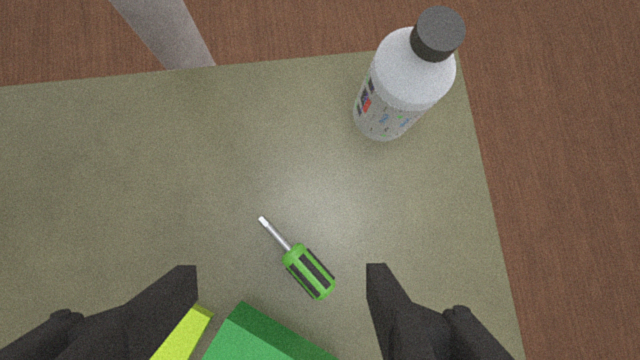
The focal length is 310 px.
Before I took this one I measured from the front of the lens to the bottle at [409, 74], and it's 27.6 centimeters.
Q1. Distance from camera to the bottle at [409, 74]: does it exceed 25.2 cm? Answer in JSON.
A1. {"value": true}

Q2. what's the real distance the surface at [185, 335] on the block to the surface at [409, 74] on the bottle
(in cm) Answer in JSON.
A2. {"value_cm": 35.8}

